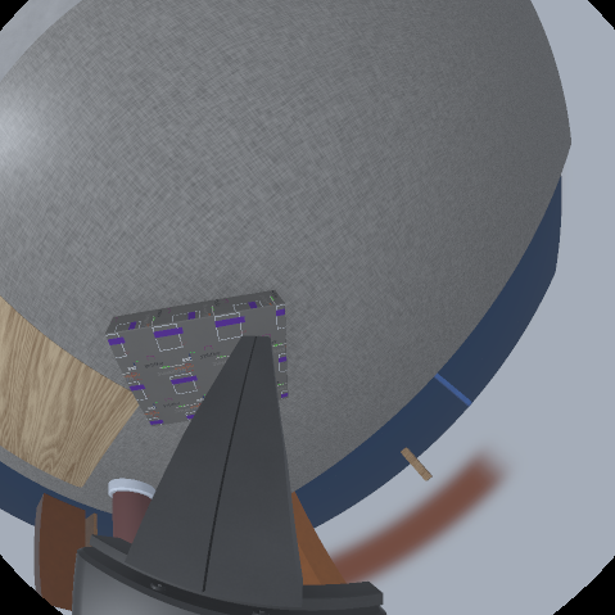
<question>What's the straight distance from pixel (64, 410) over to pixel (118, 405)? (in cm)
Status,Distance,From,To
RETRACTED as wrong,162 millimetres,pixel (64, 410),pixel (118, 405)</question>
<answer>It's about 8.6 cm.</answer>
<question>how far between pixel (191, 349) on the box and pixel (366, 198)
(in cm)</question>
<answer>About 21.8 cm apart.</answer>
